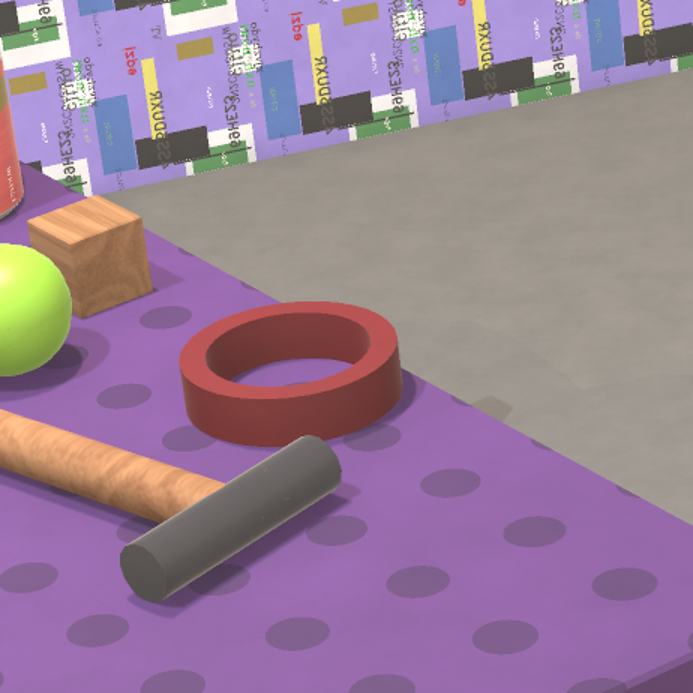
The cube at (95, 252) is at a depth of 1.7 m.
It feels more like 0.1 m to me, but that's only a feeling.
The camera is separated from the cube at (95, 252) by 1.7 m.
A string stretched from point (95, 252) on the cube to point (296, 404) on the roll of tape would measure 0.2 m.
